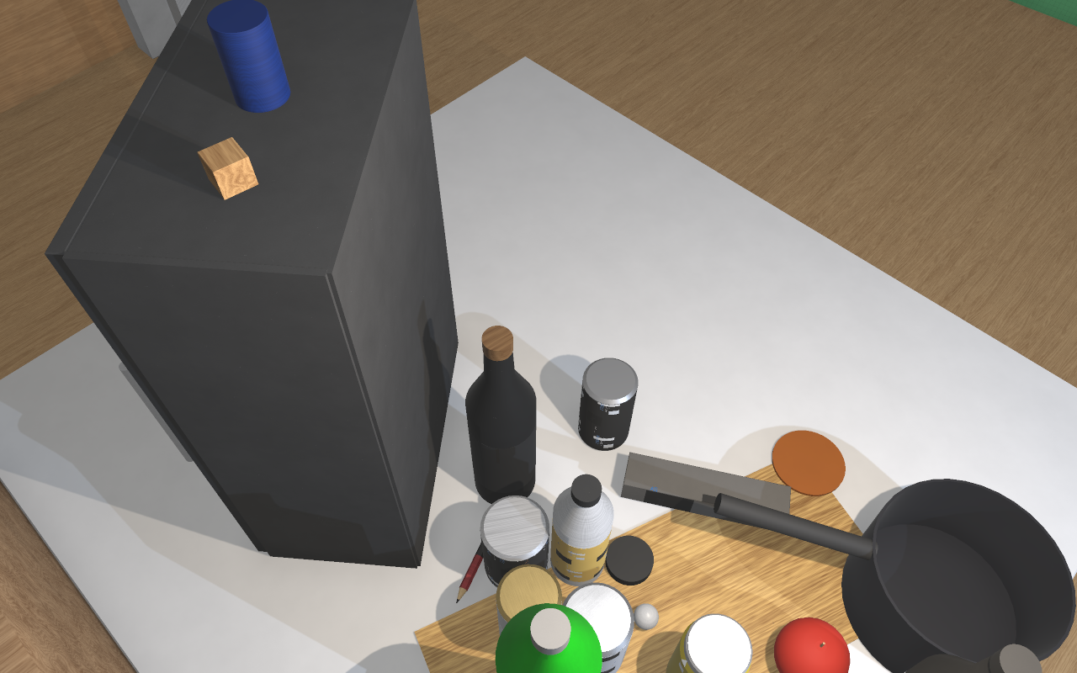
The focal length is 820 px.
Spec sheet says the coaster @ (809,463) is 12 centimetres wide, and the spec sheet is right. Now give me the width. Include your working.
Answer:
Actual size ≈ 12.0 cm (from the question)
Answer: 12.0 cm
